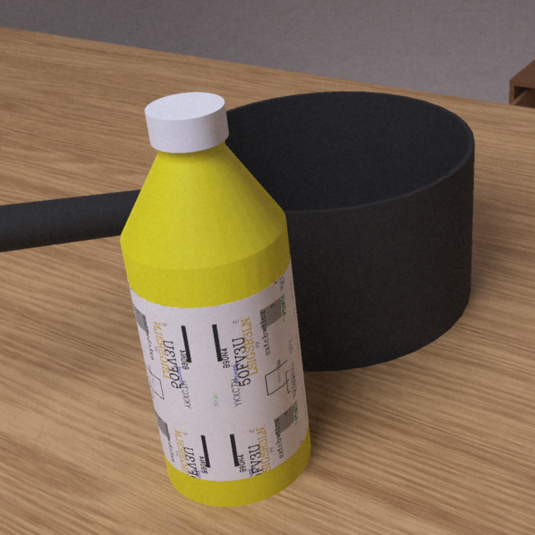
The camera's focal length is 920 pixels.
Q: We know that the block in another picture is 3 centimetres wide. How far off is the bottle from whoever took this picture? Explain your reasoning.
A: True size ≈ 6.4 cm
Opposite edges: (134, 314), (292, 283)
Size in pixels = √((292 - 134)² + (314 - 283)²) = 161 px
Depth = focal length · true size / size in pixels = 920 · 6.4 / 161 = 36.6 cm
